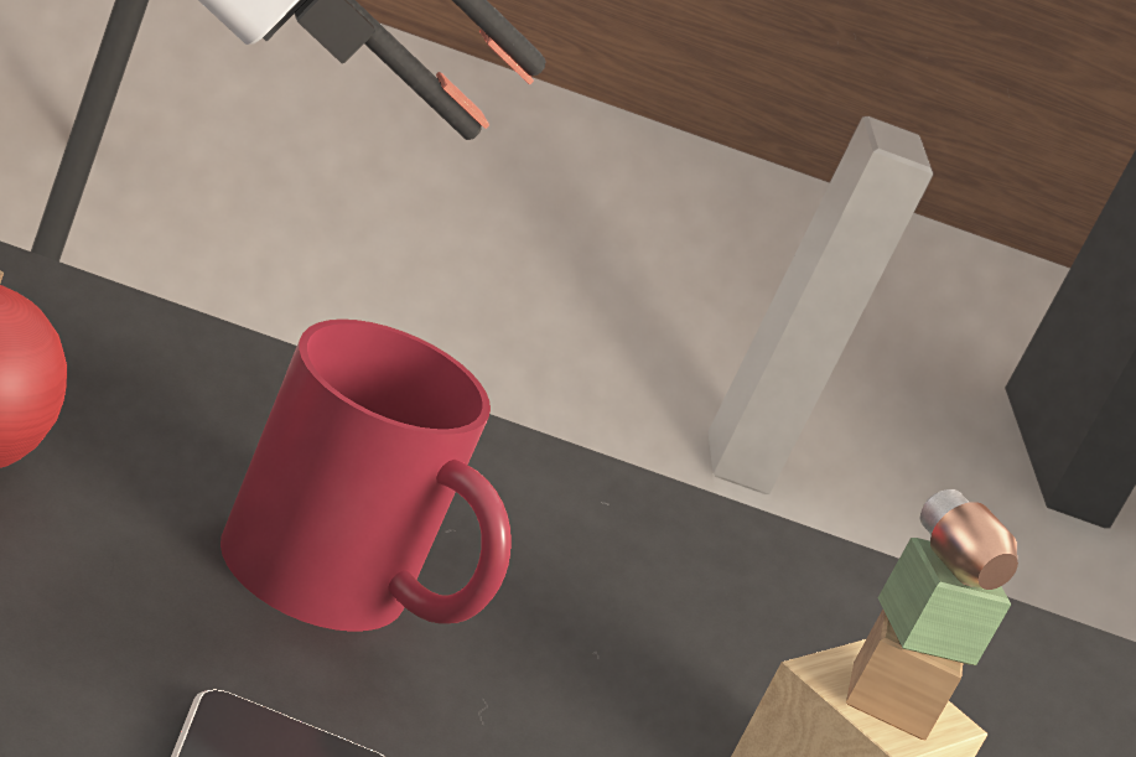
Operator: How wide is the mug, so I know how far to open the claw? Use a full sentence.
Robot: Measured across, the mug comes to 3.7 inches.
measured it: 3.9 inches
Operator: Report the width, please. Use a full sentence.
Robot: For the mug, the width is 3.9 inches.
